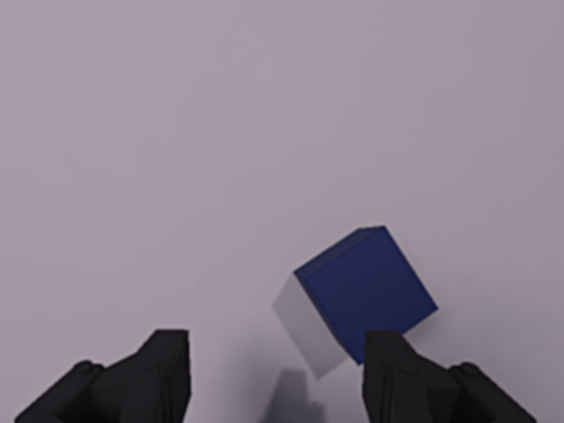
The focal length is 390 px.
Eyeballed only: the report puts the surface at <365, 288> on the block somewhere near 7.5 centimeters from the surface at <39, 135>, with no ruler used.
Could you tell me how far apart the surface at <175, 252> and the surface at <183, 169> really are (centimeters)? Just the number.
4

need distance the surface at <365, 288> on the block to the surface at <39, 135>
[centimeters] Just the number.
16.6

